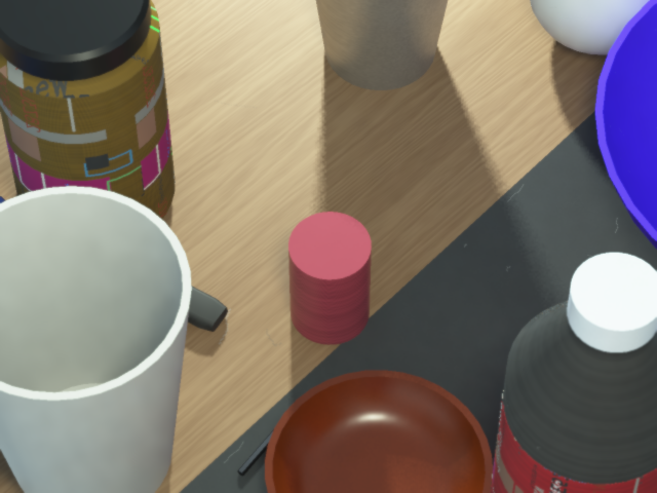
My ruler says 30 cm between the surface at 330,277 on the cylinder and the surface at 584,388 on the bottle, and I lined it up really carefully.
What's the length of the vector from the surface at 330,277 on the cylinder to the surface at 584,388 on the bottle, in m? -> 0.3 m
